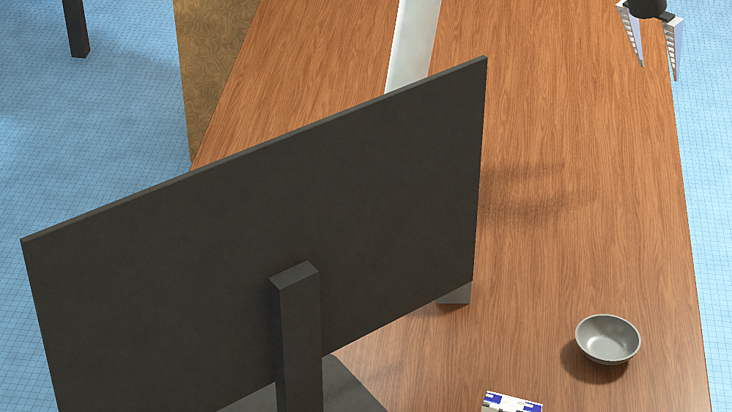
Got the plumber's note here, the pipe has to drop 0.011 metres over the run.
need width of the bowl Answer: 0.09 metres.
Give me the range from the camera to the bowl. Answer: 1.73 metres.
